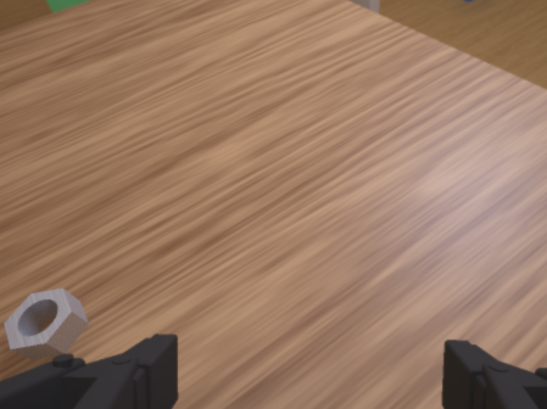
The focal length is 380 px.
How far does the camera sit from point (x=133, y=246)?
0.212 metres
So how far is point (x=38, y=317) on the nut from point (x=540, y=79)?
1.996 metres
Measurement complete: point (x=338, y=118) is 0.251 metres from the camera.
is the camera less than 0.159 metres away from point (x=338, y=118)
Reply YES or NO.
NO
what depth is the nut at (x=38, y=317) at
0.188 metres
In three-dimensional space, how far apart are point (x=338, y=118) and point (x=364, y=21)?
0.135 metres
